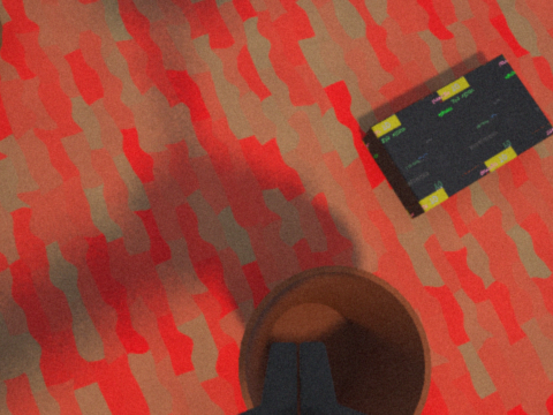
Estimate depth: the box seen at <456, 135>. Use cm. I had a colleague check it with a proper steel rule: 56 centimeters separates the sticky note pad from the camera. 32
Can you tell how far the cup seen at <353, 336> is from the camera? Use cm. 31.4
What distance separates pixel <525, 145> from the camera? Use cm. 32.1
